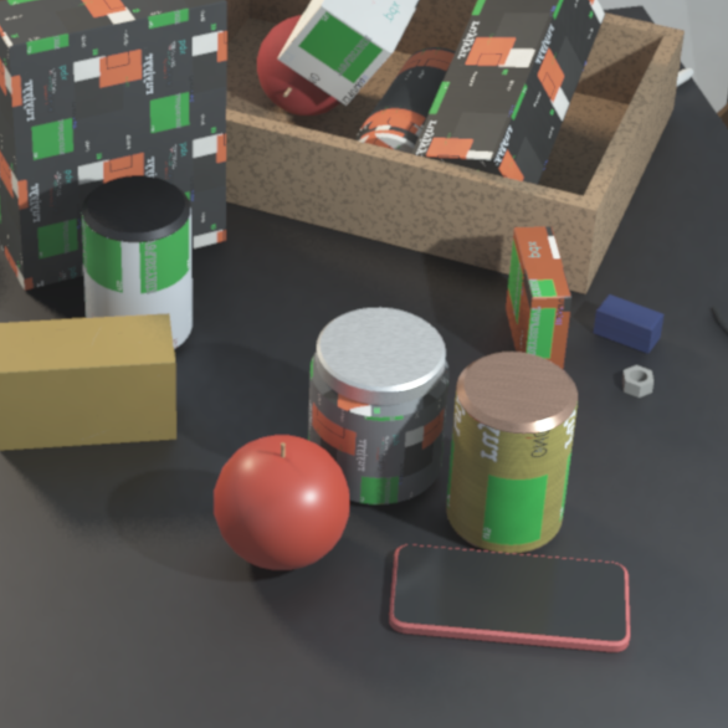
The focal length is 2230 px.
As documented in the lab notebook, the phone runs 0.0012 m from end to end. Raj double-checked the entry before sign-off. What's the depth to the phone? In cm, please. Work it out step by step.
0.0012 m can't be right, so I'll go by the picture.
Real size ≈ 14.4 cm
Opposite edges: (391, 587), (628, 608)
Size in pixels = √((628 - 391)² + (608 - 587)²) = 238 px
Depth = focal length × real size / size in pixels = 2230 × 14.4 / 238 = 134.9 cm
